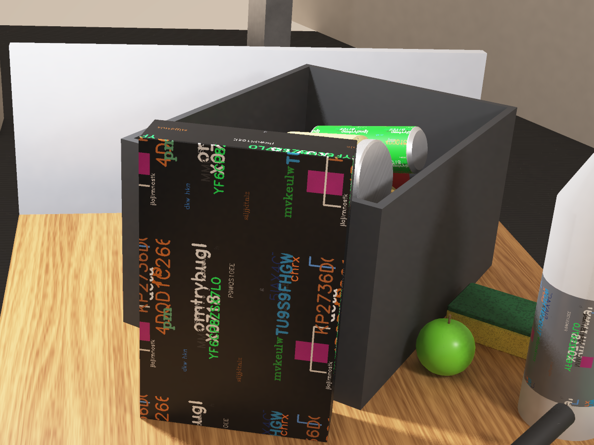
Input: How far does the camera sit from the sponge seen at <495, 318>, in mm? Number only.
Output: 1078
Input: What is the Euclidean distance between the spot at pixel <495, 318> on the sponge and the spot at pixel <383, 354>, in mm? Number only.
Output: 167
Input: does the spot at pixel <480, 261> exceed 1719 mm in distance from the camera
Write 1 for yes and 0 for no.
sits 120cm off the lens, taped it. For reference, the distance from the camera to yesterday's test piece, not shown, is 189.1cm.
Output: 0
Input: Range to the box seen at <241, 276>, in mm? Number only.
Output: 830
